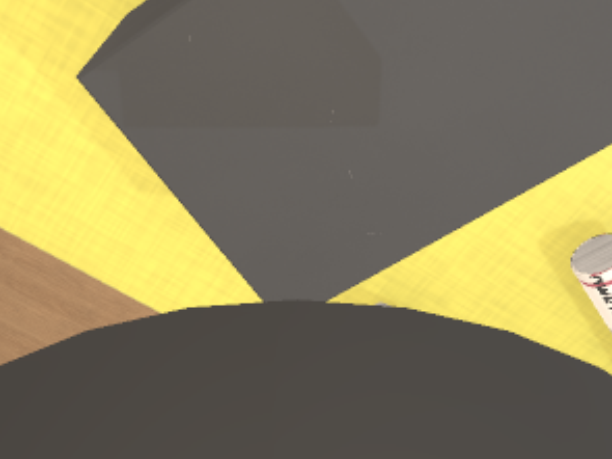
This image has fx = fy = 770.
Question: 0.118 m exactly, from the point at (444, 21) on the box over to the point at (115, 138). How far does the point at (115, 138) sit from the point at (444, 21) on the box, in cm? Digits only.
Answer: 11.8

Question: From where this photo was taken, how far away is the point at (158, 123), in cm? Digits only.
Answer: 17.3

